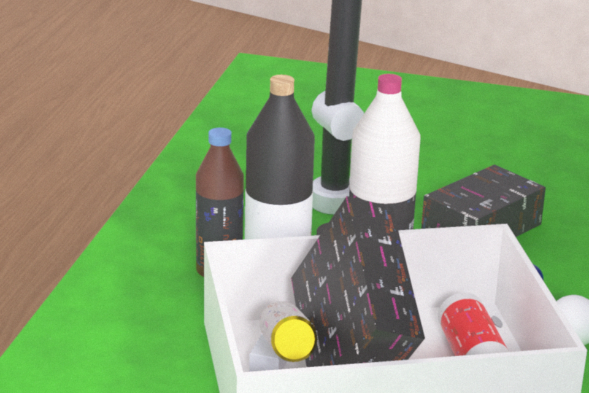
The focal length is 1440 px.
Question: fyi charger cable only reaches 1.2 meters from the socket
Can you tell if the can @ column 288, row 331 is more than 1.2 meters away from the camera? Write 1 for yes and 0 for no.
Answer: 1

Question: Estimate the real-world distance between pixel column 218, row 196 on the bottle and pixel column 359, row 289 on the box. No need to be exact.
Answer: 0.3 meters.

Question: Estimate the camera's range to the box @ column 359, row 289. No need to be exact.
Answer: 1.6 meters.

